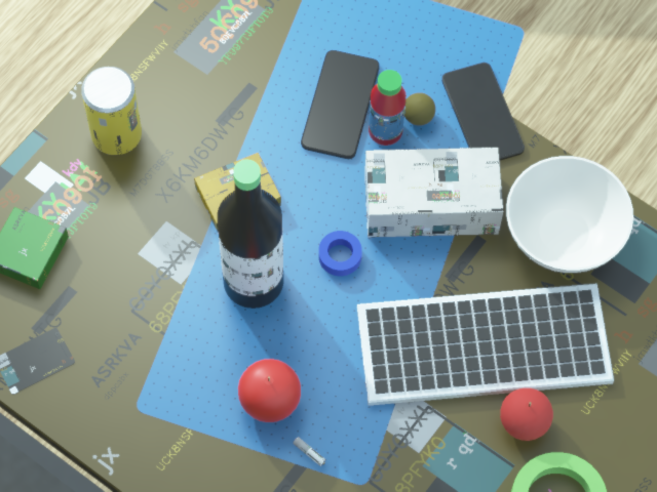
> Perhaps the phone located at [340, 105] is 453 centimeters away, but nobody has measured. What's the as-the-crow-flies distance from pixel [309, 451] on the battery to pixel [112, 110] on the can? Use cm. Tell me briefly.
I get 49 centimeters.
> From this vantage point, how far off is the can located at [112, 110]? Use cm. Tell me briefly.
Looks like 229 centimeters.
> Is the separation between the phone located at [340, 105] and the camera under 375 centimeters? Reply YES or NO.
YES.
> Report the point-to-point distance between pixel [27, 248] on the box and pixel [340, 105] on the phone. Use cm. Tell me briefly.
Somewhere around 45 centimeters.
